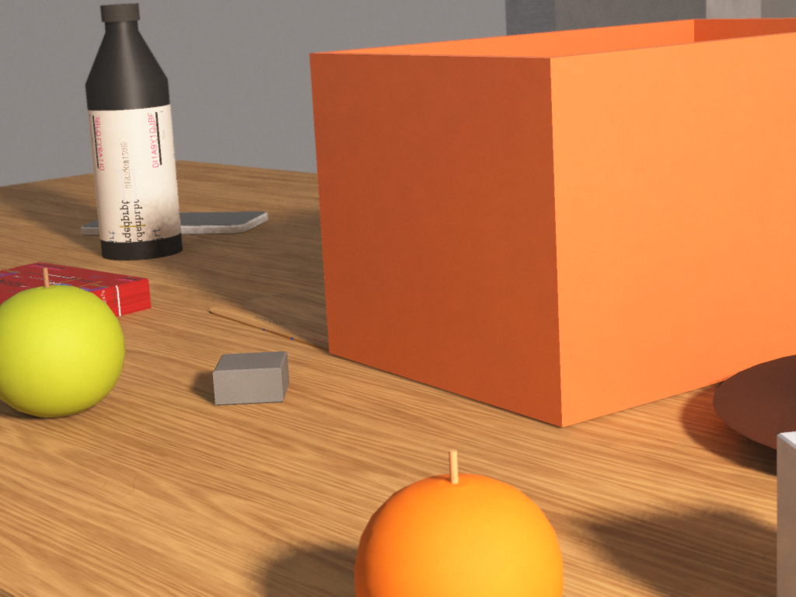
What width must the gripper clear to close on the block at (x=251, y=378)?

39 millimetres

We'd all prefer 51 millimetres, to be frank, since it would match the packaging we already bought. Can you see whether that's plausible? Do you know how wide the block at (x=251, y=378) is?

39 millimetres

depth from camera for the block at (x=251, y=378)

758 millimetres

